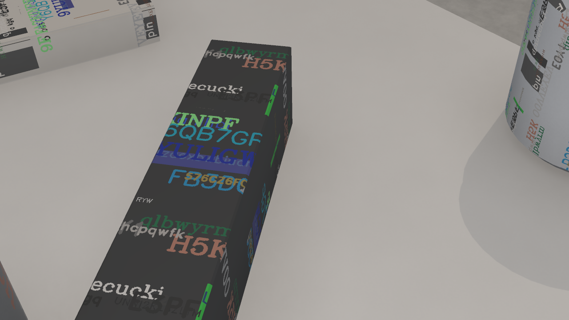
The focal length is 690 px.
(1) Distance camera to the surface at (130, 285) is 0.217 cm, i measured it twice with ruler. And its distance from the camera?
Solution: About 0.217 m, going by the photo. Is 0.217 cm a typo?
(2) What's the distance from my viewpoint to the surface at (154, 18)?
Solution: 0.394 m.
